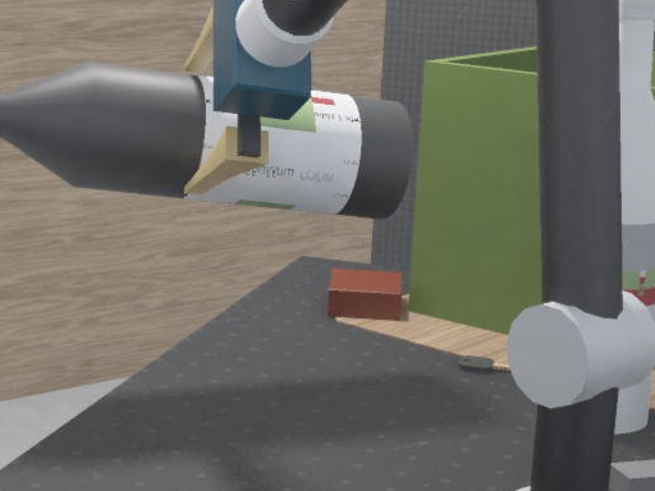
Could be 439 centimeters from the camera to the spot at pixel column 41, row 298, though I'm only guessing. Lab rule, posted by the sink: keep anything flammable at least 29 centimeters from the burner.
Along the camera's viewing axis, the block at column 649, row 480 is 93.3 centimeters out.
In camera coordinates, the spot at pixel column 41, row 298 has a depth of 372.9 centimeters.
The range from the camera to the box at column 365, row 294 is 128 centimeters.
